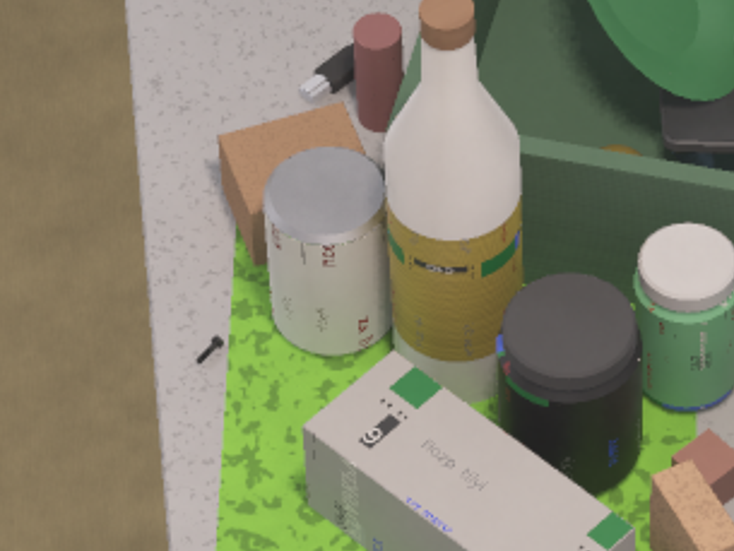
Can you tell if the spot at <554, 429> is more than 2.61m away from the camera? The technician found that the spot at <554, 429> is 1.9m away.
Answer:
No.
